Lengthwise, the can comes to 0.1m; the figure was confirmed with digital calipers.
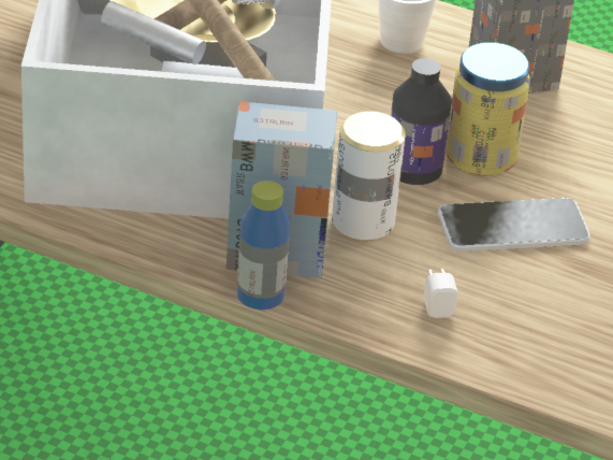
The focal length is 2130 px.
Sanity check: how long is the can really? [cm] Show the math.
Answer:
Physical span ≈ 10.0 cm, as given
So the length is 10.0 cm.
